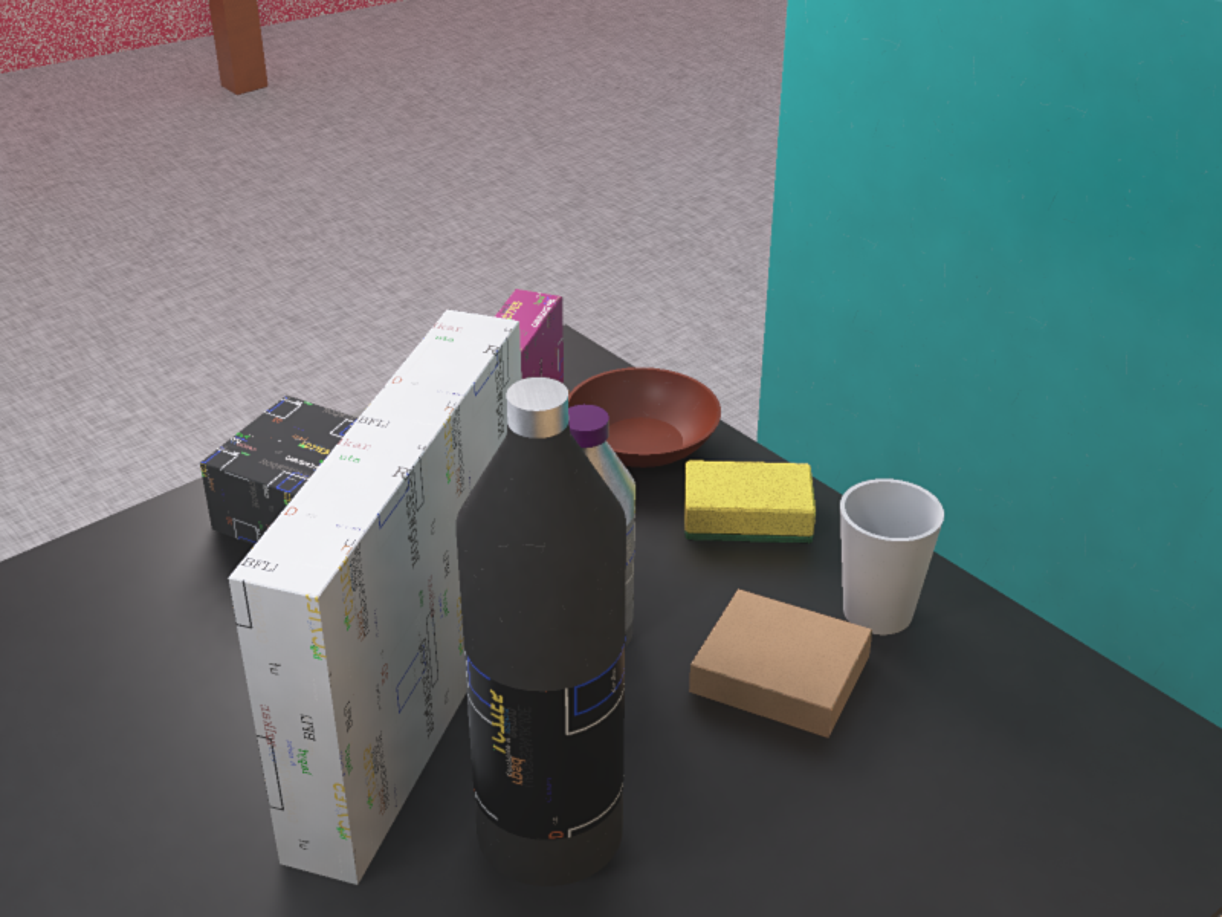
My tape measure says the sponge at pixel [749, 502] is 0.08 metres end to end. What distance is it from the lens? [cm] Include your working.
Real size ~ 8.0 cm (from the question)
Endpoints: (685, 502), (813, 502)
Size in pixels = 813 - 685 = 128 px
Focal length ~ 1550 px
Depth = focal length * real size / size in pixels = 1550 * 8.0 / 128 = 96.9 cm
